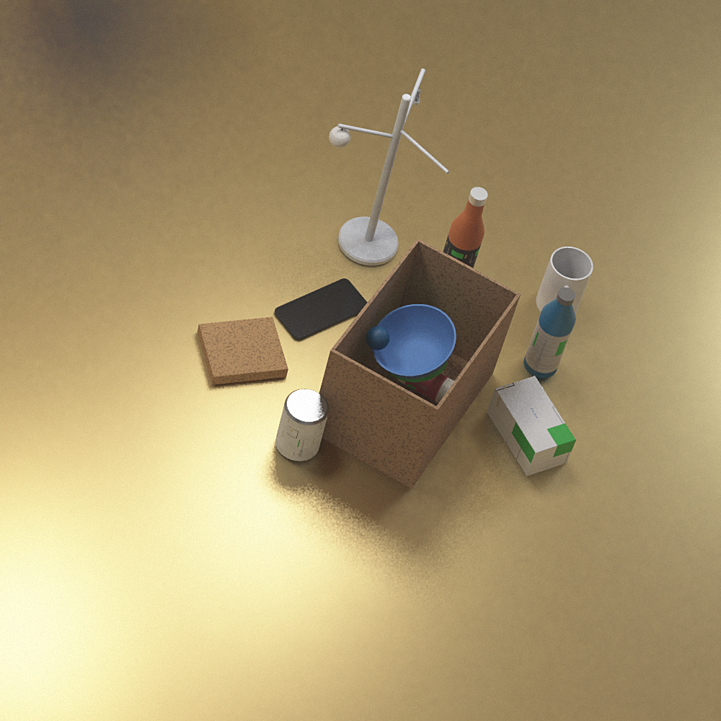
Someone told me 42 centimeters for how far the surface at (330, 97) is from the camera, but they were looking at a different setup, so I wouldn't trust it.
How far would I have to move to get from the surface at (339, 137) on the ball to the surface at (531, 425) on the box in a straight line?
58 centimeters
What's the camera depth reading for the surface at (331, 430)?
404 centimeters
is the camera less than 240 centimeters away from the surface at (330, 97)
no
